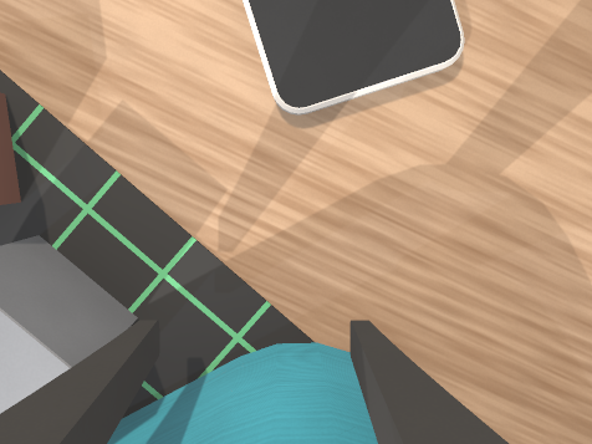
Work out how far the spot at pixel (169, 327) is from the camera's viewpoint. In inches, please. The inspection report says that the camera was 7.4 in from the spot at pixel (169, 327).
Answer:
7.4 in
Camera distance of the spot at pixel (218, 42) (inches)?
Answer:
6.9 in
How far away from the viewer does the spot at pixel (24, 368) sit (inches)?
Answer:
5.3 in
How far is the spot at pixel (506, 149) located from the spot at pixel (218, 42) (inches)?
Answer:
4.9 in
